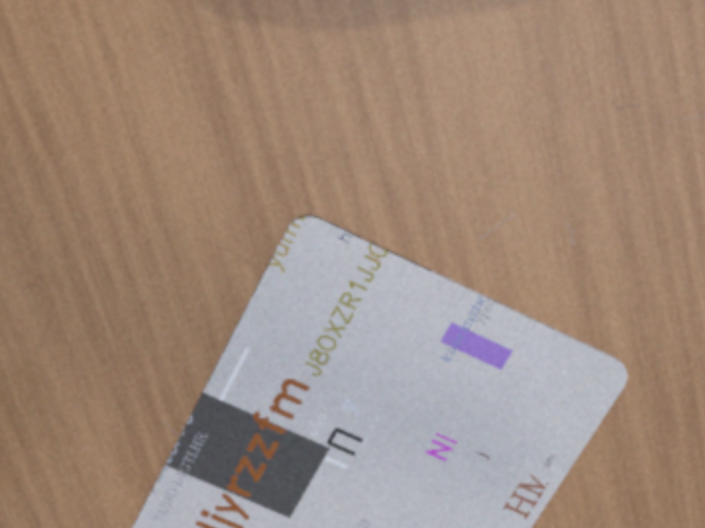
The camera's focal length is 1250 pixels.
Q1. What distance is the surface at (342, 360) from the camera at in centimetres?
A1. Depth: 17.9 centimeters.

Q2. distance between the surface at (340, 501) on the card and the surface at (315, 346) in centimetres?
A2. Around 2.6 centimeters, point to point.

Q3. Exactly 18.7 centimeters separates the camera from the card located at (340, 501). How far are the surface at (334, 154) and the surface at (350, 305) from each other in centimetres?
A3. It comes to 2.2 centimeters.

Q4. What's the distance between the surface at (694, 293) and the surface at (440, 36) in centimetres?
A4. I get 5.2 centimeters.

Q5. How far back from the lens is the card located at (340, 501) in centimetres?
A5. From what you told me, 18.7 centimeters.

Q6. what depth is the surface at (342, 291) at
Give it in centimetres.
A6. 17.5 centimeters.

